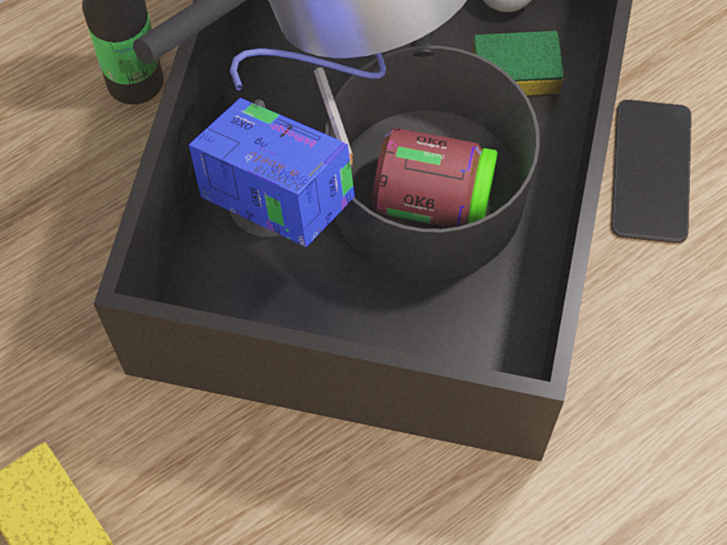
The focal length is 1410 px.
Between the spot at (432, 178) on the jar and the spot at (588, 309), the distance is 0.2 m.
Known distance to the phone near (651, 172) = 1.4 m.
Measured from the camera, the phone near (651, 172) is 1.4 m away.
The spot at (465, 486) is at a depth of 1.28 m.
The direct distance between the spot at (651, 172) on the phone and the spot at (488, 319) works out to 0.23 m.
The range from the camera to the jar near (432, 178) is 1.31 m.
